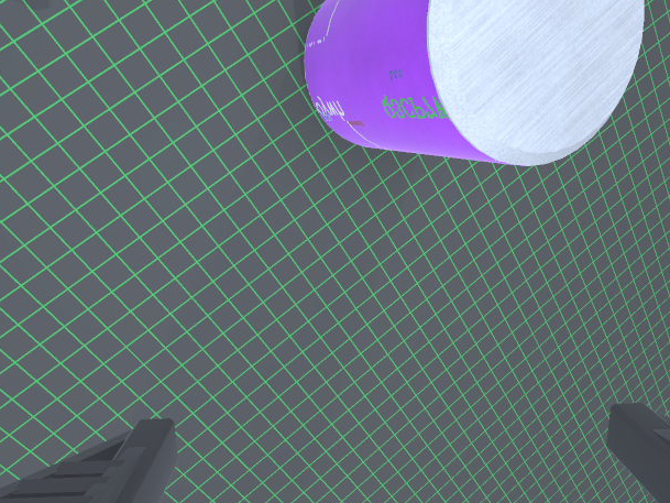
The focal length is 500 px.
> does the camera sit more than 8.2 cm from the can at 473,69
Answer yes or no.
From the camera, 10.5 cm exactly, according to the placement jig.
Yes
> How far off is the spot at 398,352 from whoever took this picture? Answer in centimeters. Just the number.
22.7
